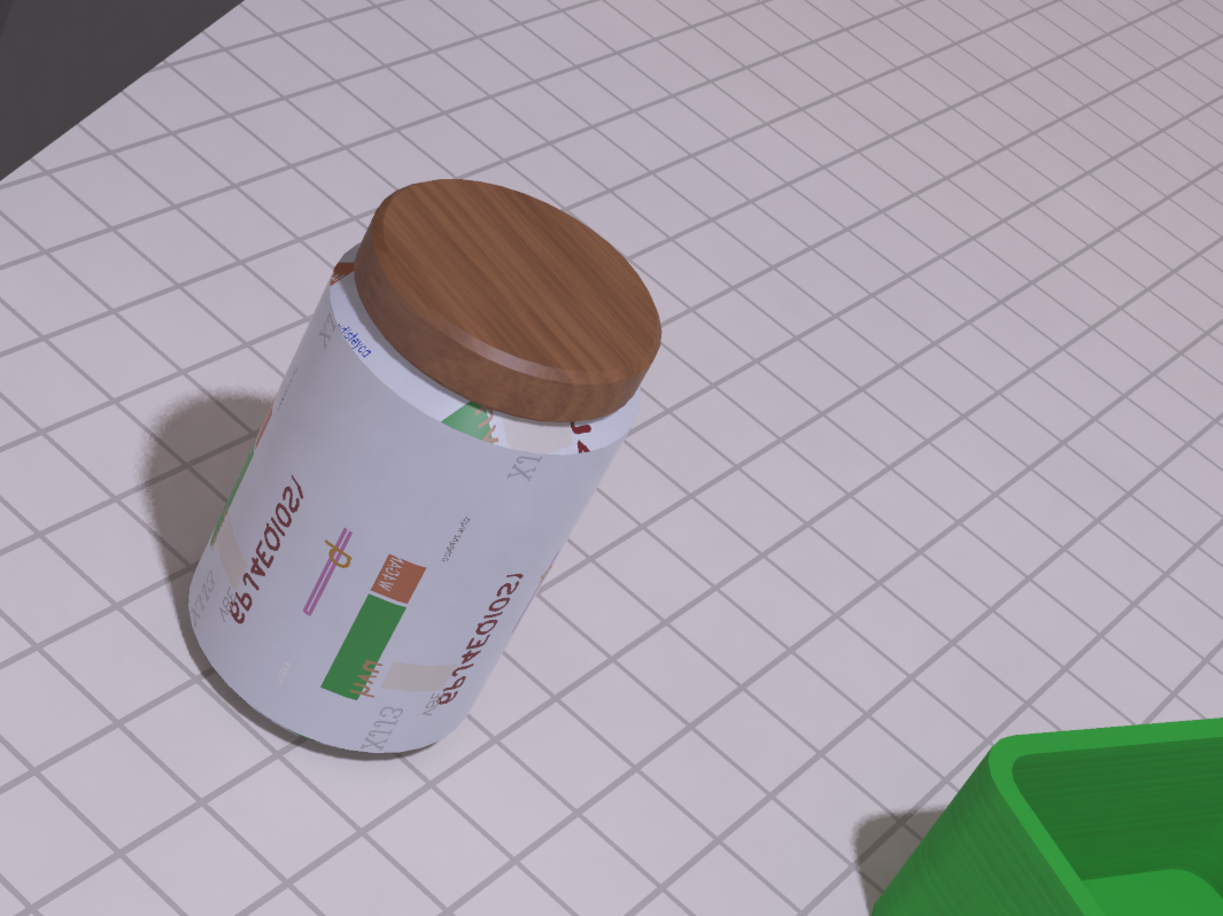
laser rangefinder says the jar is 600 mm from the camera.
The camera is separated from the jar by 600 mm.
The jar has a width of 79 mm.
